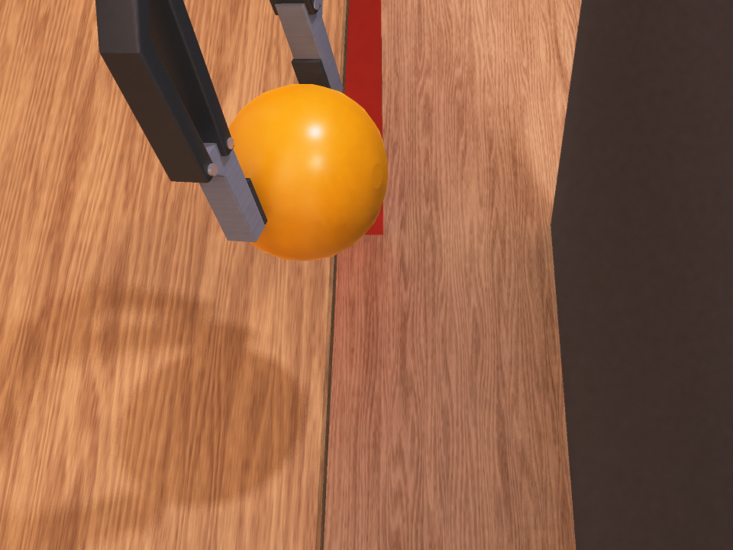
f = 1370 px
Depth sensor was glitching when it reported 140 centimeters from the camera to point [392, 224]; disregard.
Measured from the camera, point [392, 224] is 182.3 centimeters away.
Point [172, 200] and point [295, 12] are 22.2 centimeters apart.
